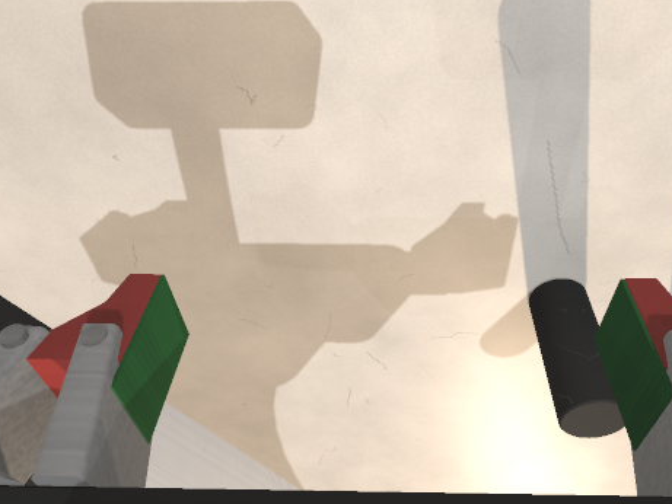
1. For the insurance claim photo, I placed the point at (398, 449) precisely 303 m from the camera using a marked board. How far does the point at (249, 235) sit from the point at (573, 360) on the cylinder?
Roughly 127 millimetres.
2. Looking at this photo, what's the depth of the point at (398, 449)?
Roughly 303 millimetres. The 303 m figure must have the wrong number or unit.
